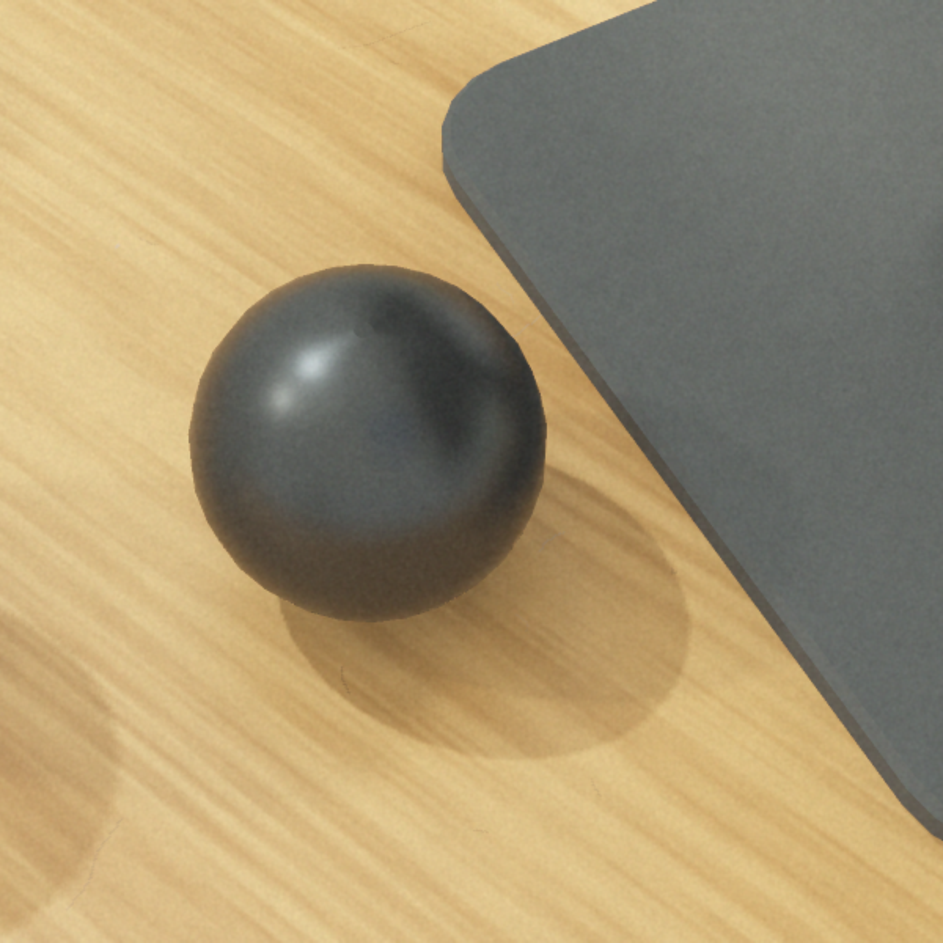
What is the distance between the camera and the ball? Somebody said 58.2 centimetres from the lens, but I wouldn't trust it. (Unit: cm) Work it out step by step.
Actual size ≈ 6.5 cm
Opposite edges: (189, 443), (546, 443)
Size in the image = 546 − 189 = 357 px
Focal length ≈ 2560 px
Distance from the camera = focal length × actual size ÷ size in the image = 2560 × 6.5 ÷ 357 = 46.6 cm
